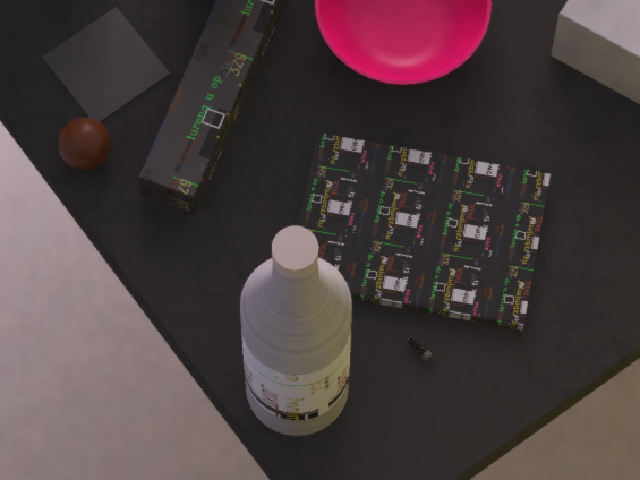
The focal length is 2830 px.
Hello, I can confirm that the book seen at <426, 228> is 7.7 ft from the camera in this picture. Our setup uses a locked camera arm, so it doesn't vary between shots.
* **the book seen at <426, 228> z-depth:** 7.7 ft
